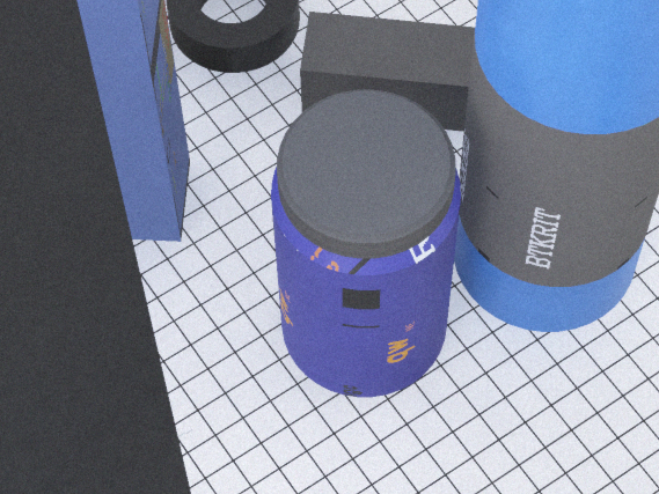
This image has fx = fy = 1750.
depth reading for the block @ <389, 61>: 28.6 inches
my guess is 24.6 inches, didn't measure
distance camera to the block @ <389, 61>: 28.6 inches
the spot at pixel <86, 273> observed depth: 14.6 inches
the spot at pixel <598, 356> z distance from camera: 27.6 inches
